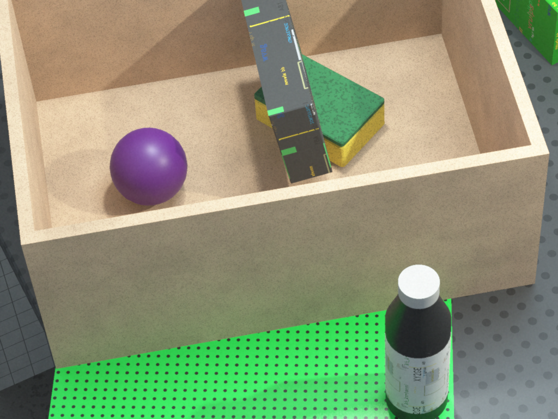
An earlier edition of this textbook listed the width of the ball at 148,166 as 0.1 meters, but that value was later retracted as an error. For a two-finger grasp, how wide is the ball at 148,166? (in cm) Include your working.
Depth ≈ 148.7 cm
Edges: (113, 149), (182, 183)
Apparent size = √((182 − 113)² + (183 − 149)²) = 77 px
Focal length ≈ 1750 px
True size = depth × apparent size / focal length = 148.7 × 77 / 1750 = 6.5 cm
